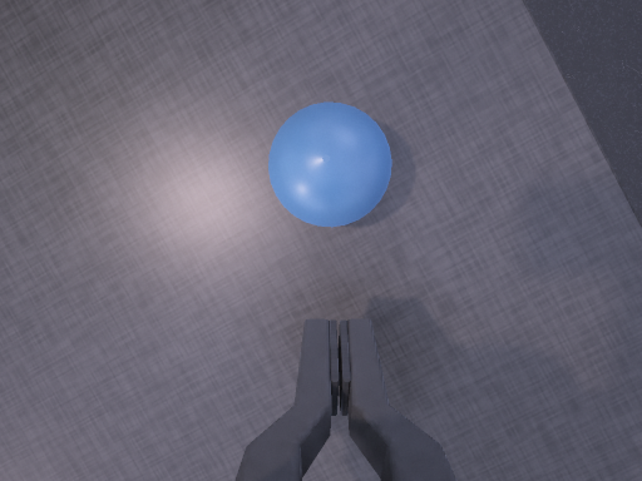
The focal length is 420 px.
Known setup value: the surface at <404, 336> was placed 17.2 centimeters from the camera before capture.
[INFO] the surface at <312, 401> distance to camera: 10.3 centimeters
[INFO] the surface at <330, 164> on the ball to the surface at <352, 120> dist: 1.6 centimeters
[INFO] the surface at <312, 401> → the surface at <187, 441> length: 10.7 centimeters
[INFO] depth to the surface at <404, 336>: 17.2 centimeters
